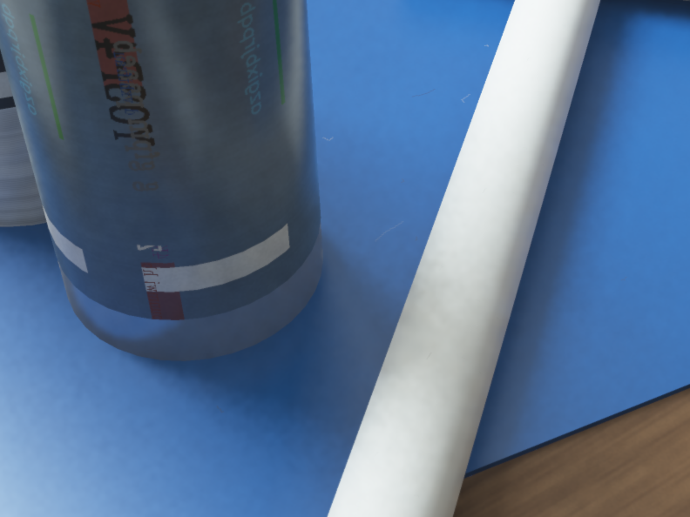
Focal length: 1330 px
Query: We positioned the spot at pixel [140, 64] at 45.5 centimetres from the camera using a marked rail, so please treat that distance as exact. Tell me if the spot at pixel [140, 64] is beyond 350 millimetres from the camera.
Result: Yes
